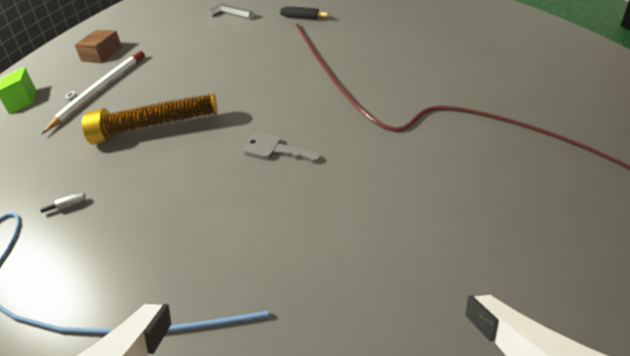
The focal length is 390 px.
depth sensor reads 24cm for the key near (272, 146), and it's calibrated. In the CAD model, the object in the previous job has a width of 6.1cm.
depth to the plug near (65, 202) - 21.2cm
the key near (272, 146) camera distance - 24cm
